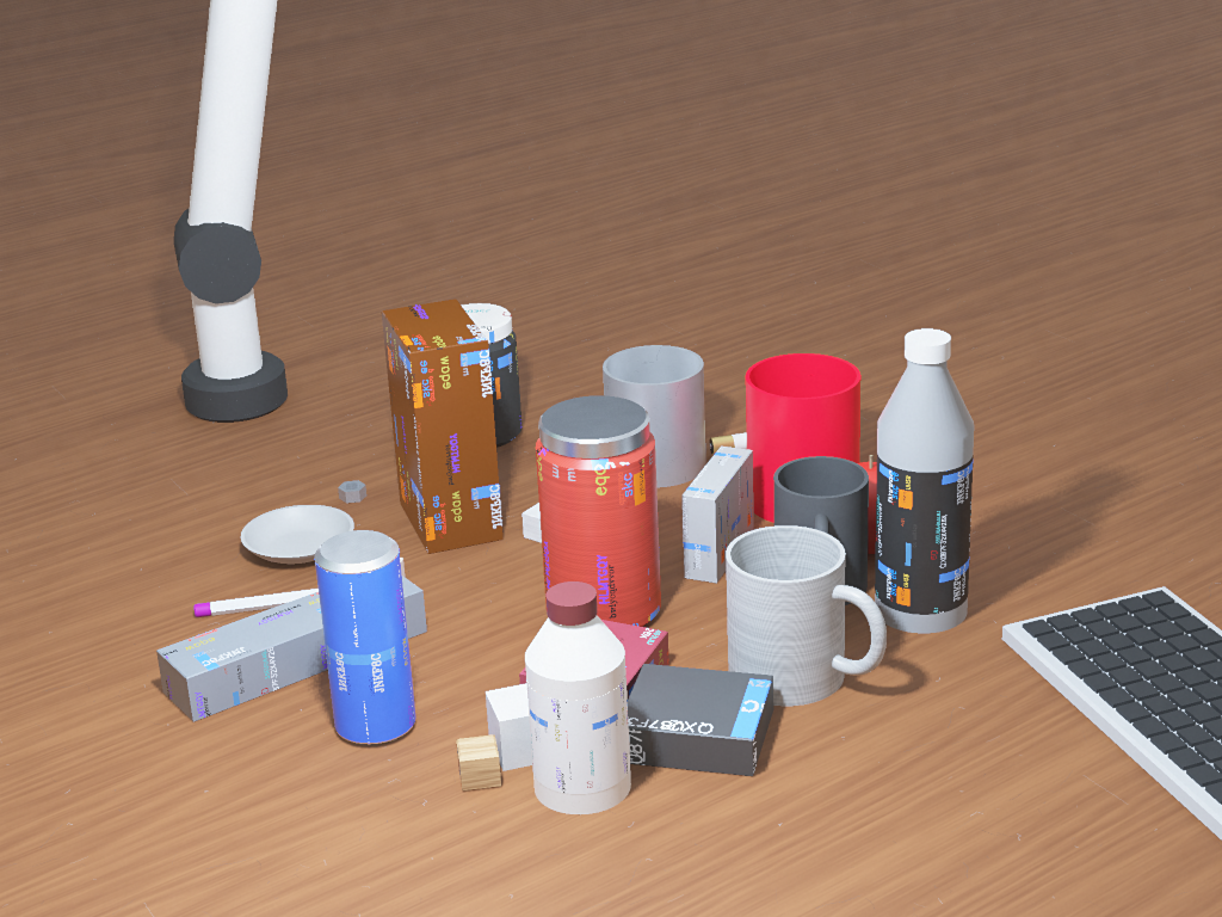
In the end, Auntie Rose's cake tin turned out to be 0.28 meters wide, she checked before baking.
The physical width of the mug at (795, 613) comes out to 0.1 meters.
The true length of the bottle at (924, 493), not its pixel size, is 0.21 meters.
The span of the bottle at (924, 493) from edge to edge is 0.06 meters.
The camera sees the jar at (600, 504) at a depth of 1.39 meters.
